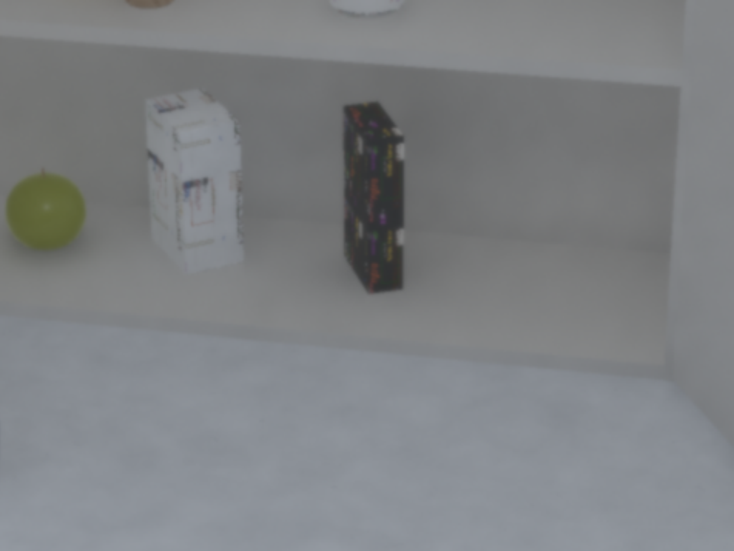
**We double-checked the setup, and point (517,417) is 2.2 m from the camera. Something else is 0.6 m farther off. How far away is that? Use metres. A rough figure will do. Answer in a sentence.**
That comes to 2.8 m.

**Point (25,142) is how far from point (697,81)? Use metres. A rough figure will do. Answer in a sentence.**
Measured point to point, point (697,81) and point (25,142) are 0.7 m apart.

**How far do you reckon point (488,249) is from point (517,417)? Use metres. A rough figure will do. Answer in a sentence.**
The straight-line distance between point (488,249) and point (517,417) is 0.3 m.

